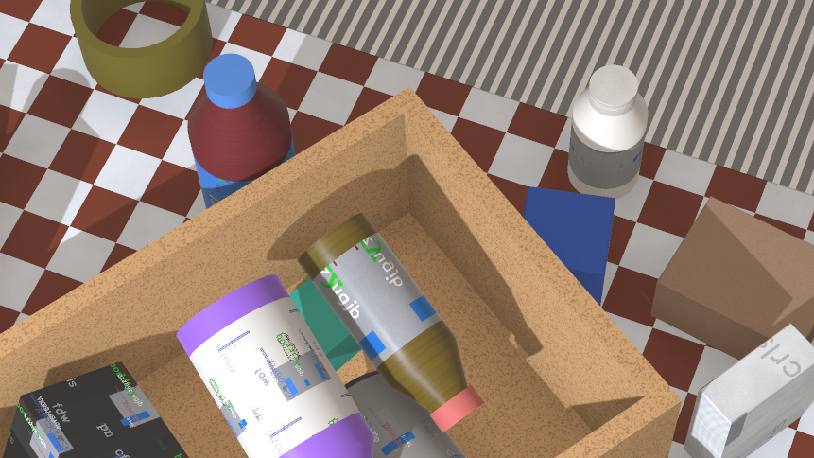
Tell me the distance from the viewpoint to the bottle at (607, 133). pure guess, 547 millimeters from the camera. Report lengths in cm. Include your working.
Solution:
Physical size ≈ 4.6 cm
Edges: (571, 125), (644, 136)
Size in pixels = √((644 − 571)² + (136 − 125)²) = 74 px
Focal length ≈ 1840 px
Depth = focal length × physical size / size in pixels = 1840 × 4.6 / 74 = 114.4 cm
